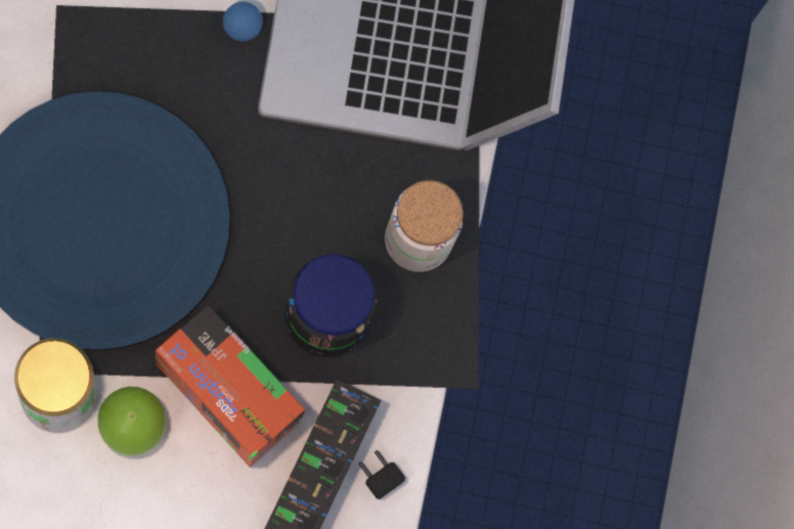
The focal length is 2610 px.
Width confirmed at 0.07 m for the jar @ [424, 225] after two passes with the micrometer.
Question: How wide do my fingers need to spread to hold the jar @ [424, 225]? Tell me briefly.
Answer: 0.07 m wide.

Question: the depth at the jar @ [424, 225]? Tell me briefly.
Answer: The camera is 2.68 m from the jar @ [424, 225].

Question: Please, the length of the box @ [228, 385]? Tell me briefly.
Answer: 0.15 m end to end.

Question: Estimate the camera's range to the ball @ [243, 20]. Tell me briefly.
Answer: The depth is 2.84 m.

